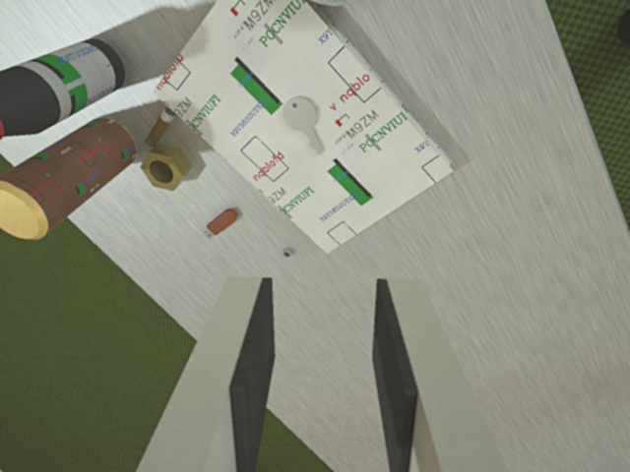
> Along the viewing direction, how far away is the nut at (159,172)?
42.9 cm
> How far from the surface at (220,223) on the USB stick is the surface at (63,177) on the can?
15.3 cm
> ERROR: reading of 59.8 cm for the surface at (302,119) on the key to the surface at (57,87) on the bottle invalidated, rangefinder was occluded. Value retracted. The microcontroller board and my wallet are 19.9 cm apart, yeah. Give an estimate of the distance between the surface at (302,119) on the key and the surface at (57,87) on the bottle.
18.2 cm
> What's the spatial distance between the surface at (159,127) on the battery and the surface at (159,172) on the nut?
5.1 cm
